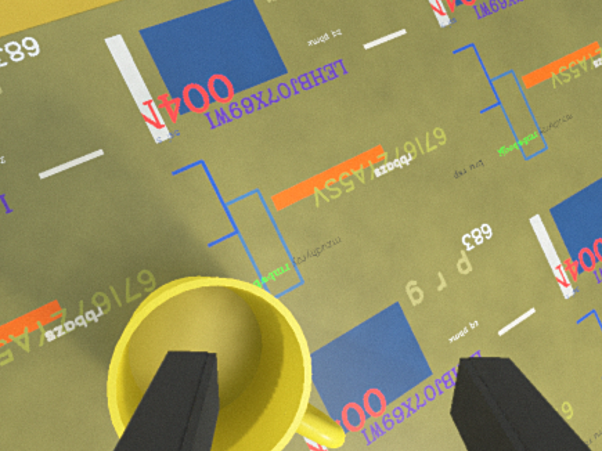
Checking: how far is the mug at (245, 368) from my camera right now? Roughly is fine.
24 centimeters.
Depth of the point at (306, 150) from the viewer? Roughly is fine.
27 centimeters.
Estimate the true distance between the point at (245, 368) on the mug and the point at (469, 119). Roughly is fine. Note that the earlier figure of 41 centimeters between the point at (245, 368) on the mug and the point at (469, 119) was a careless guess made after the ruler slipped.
22 centimeters.
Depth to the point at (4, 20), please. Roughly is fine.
77 centimeters.
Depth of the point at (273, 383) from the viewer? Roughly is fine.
21 centimeters.
